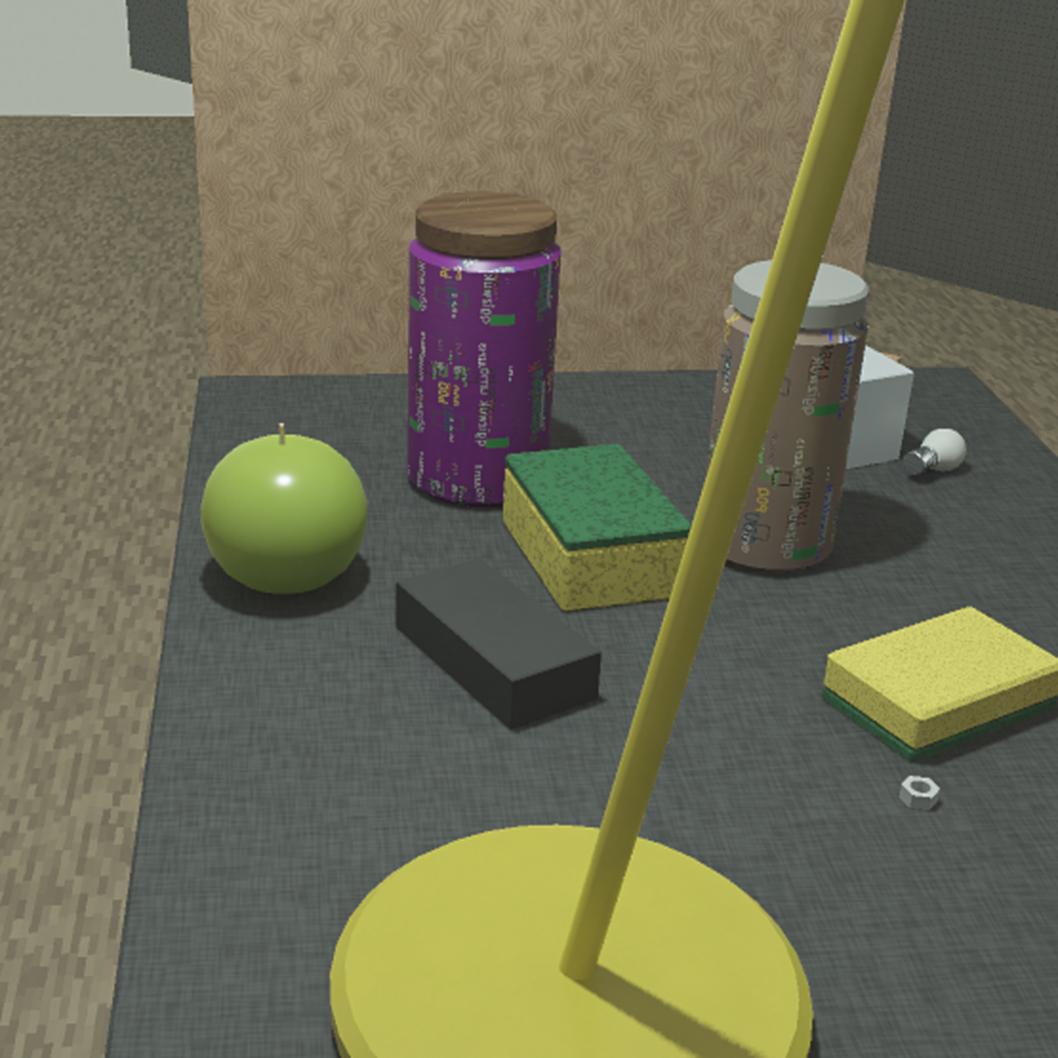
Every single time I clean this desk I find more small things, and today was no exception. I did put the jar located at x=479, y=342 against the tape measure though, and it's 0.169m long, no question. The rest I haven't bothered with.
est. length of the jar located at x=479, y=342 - 0.169m
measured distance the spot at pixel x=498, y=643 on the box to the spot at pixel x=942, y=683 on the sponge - 0.195m
